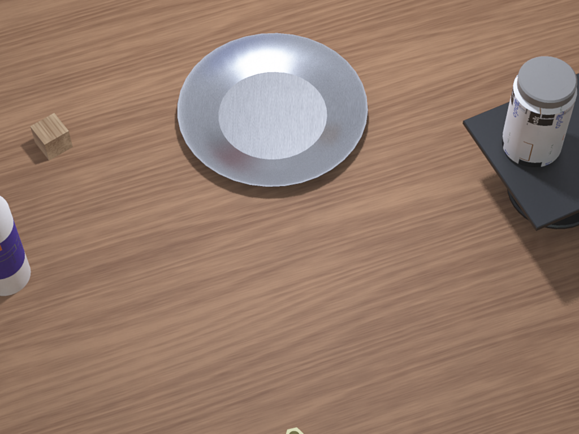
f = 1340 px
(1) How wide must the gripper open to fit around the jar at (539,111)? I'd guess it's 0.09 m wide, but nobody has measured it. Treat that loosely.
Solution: Probably around 0.07 m.
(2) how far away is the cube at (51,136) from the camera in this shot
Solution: The depth is 1.7 m.
